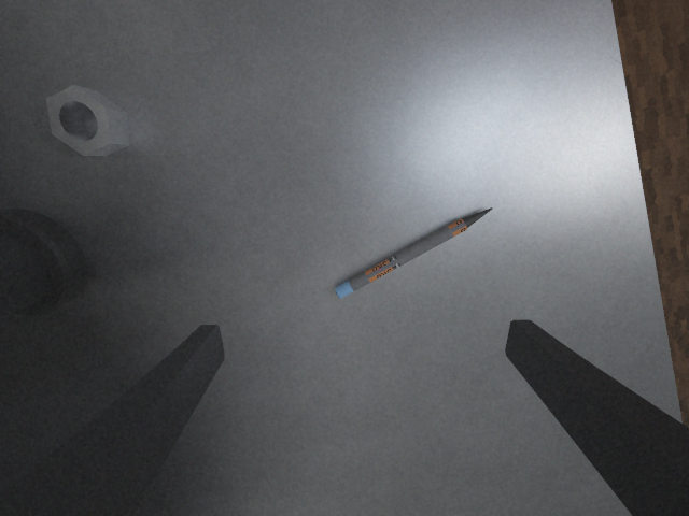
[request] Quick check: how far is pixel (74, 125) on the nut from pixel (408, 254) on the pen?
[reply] 26.6 centimeters
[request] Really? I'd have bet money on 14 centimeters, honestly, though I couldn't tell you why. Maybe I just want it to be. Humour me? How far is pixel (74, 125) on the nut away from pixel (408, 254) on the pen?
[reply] 26.6 centimeters
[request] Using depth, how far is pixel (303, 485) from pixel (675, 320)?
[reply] 147.1 centimeters
